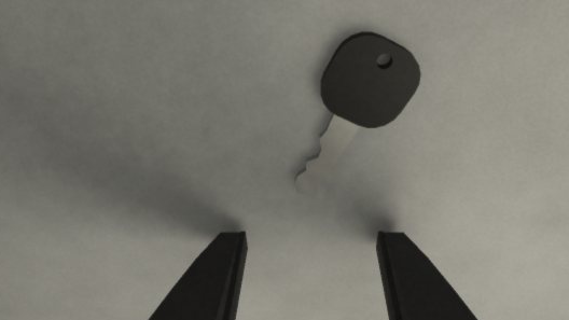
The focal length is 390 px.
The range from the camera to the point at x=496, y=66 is 9.9 centimeters.
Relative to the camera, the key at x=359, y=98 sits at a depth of 10.3 centimeters.
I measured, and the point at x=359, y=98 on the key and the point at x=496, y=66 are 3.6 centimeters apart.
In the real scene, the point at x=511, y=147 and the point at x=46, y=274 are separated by 17.1 centimeters, point to point.
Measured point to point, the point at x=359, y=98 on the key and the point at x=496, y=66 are 3.6 centimeters apart.
